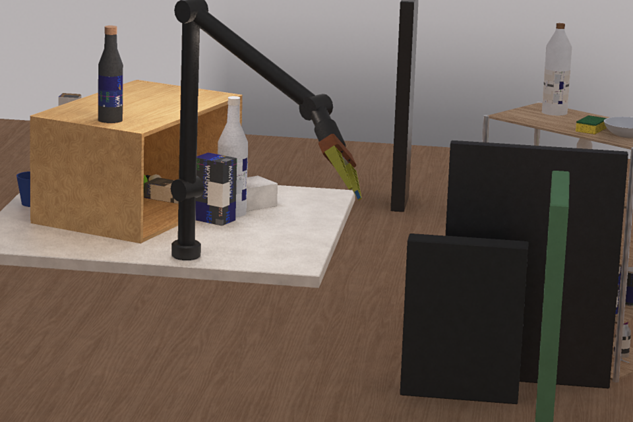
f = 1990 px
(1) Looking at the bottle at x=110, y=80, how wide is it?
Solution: 6 centimeters
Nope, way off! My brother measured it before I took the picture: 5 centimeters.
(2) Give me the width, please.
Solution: 5 centimeters
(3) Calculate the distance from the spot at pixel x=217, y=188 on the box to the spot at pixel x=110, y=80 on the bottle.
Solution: 34 centimeters
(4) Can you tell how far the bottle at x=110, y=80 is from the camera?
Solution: 409 centimeters
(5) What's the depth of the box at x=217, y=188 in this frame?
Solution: 423 centimeters
